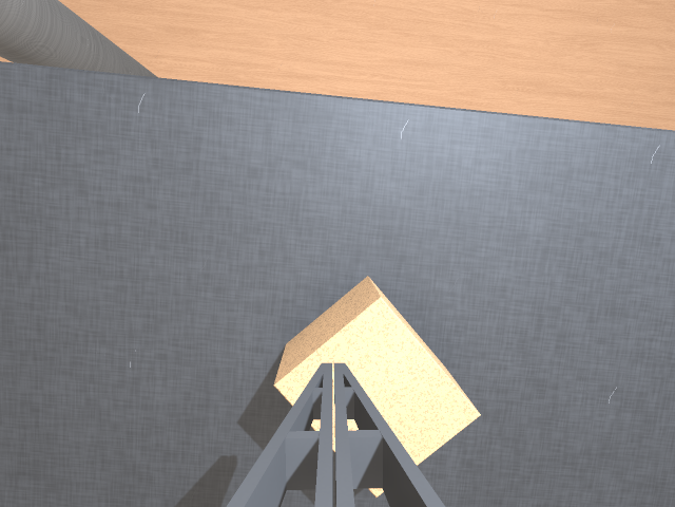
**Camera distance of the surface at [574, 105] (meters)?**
About 0.939 m.

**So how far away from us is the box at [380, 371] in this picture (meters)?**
About 0.227 m.

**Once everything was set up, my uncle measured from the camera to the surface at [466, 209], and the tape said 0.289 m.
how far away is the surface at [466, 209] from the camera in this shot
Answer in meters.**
0.289 m.

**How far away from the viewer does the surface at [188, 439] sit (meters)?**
About 0.304 m.

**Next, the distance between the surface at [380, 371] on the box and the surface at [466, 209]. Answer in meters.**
About 0.137 m.

